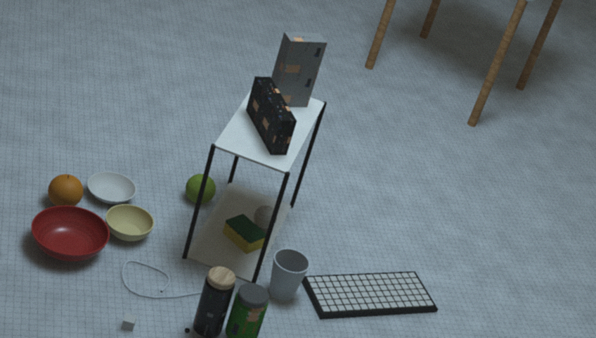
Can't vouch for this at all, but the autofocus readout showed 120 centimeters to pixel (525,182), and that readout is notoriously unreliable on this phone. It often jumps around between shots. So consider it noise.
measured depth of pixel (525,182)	306 centimeters
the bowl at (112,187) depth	253 centimeters
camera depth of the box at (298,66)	237 centimeters
